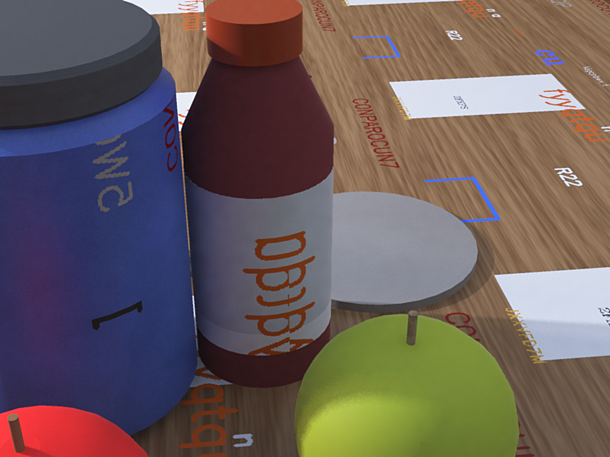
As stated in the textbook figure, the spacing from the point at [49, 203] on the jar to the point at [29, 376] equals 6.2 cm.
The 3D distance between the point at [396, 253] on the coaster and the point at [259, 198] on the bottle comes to 12.6 cm.
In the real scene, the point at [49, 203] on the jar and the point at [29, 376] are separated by 6.2 cm, point to point.
